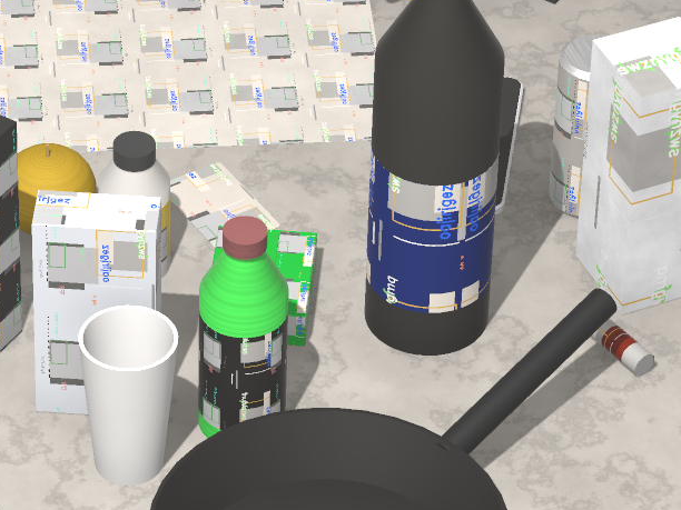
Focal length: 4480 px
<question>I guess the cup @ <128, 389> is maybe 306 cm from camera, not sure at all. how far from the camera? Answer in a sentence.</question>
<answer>Along the camera's viewing axis, the cup @ <128, 389> is 296 cm out.</answer>
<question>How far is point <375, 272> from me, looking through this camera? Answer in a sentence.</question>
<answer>The camera sees point <375, 272> at a depth of 312 cm.</answer>
